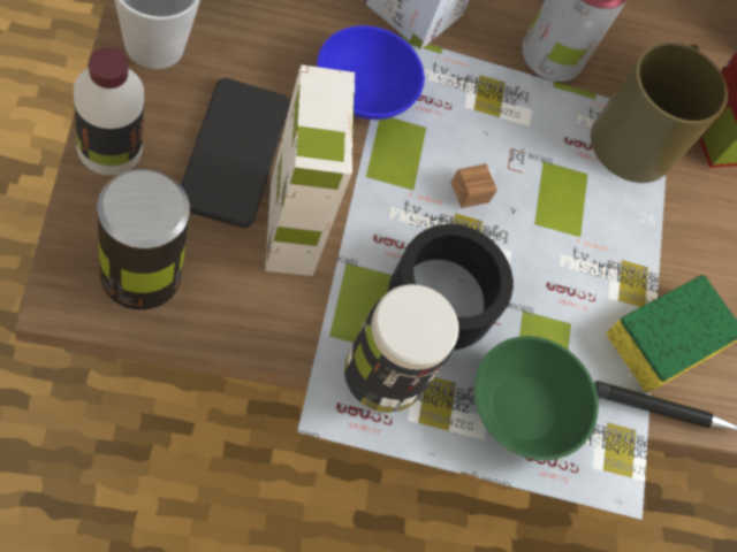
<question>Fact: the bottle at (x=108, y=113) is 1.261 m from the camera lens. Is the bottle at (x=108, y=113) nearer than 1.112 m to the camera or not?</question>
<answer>no</answer>
